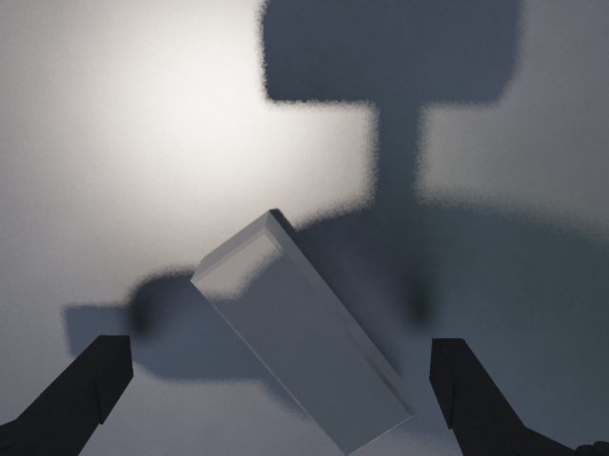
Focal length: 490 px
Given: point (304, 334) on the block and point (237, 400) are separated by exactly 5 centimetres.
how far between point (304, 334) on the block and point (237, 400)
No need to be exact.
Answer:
5 centimetres
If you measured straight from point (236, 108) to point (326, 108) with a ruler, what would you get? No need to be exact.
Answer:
3 centimetres
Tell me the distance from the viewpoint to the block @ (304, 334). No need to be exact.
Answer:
15 centimetres
